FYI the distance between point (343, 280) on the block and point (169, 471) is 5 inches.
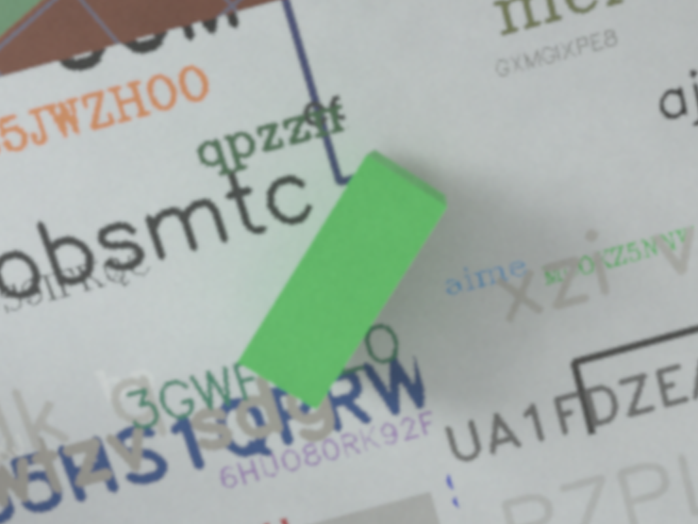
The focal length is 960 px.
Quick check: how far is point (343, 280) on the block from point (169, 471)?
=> Straight-line distance, point (343, 280) on the block to point (169, 471): 5 inches.
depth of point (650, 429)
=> In camera coordinates, point (650, 429) has a depth of 15 inches.
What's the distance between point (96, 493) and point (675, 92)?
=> Measured in 3D, the distance from point (96, 493) to point (675, 92) is 11 inches.
